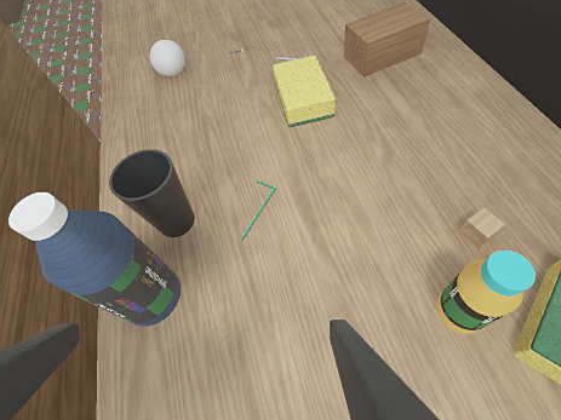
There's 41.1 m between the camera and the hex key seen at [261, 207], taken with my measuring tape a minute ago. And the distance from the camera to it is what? Roughly 41.1 cm. The 41.1 m figure must have the wrong number or unit.
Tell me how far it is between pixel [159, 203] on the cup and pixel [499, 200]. 37.6 cm
